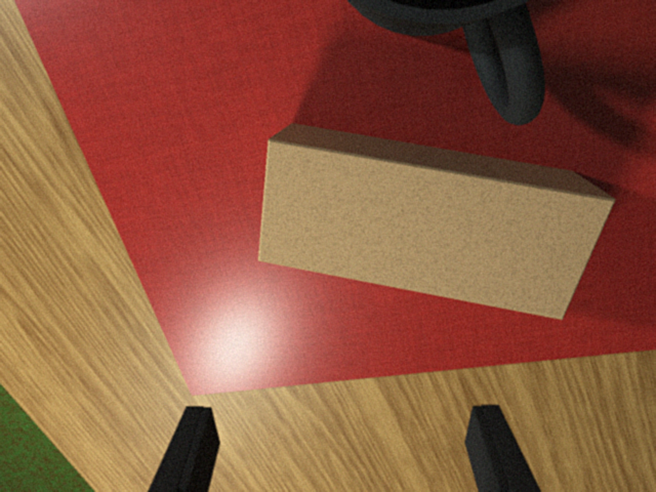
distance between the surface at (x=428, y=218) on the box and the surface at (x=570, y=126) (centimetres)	8
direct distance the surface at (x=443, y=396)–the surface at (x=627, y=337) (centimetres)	11
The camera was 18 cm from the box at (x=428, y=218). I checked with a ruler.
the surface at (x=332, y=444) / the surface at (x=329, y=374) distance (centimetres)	6
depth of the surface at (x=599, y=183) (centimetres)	21
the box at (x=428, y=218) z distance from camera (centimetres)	18
